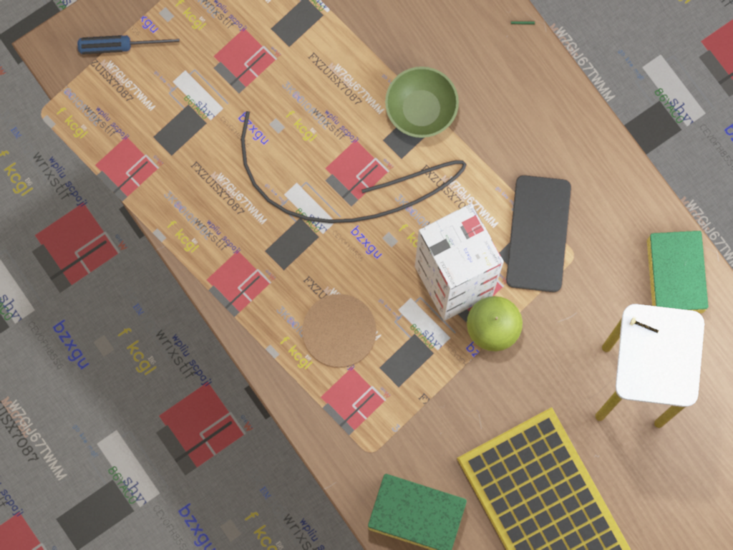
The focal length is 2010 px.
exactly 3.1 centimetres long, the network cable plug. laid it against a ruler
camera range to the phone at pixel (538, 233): 246 centimetres
